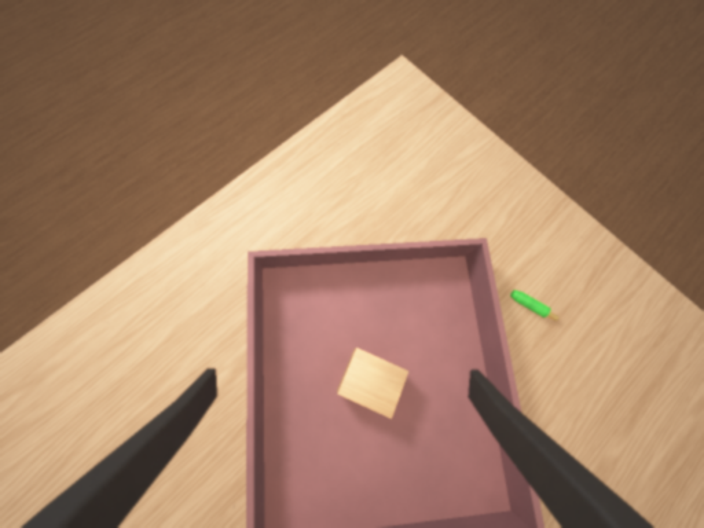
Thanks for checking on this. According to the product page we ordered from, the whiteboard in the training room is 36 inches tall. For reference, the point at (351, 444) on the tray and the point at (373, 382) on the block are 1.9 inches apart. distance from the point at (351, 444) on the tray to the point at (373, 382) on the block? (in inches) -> 1.9
